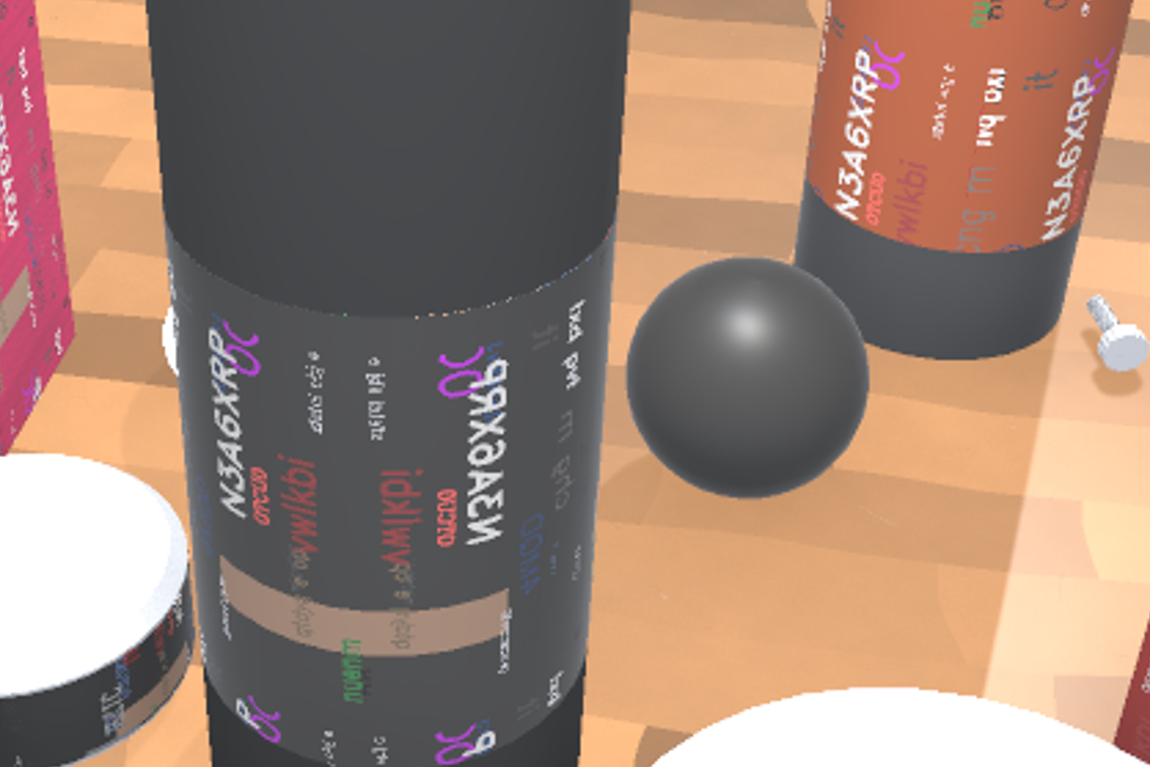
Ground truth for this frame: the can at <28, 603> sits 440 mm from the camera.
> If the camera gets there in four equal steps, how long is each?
110 mm
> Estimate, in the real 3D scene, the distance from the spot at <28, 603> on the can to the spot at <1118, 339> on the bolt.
335 mm
